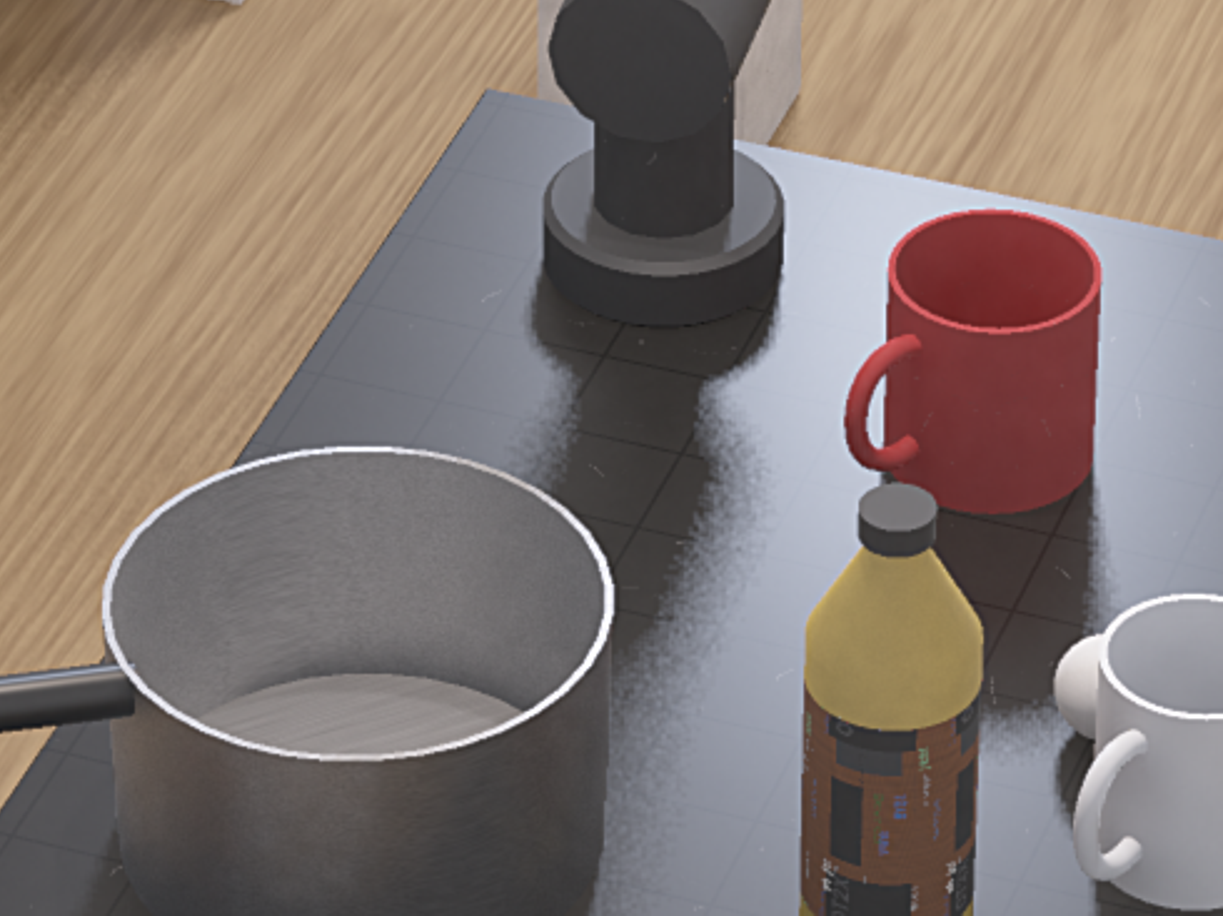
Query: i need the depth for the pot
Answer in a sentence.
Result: The z-distance from the camera to the pot is 3.2 m.
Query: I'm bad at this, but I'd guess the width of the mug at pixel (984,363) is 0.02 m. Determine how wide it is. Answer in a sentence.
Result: In reality, the mug at pixel (984,363) is 0.1 m wide.
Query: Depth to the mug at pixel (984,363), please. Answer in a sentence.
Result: The mug at pixel (984,363) sits 3.27 m from the camera.
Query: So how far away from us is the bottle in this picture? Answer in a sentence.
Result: The camera is separated from the bottle by 2.99 m.
